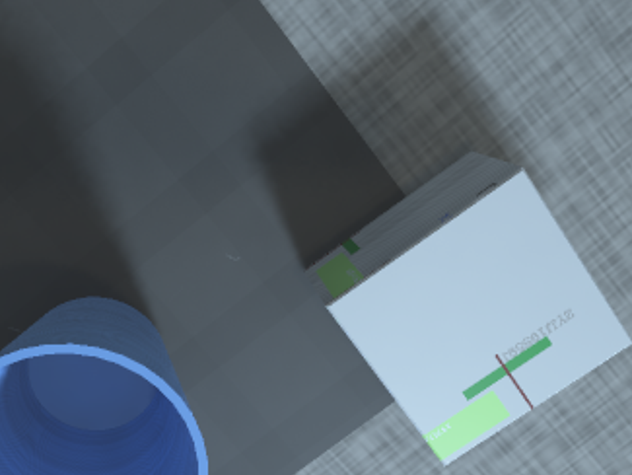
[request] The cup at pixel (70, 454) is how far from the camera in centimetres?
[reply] I'd estimate 29.2 cm.
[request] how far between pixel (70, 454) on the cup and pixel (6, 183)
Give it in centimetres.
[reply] It's about 11.1 cm.
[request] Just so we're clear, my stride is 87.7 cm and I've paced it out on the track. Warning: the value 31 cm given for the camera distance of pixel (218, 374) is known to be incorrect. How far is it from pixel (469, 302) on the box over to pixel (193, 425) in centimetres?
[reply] Just about 10.9 cm.
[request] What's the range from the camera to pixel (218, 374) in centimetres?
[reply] 31.8 cm from the camera.
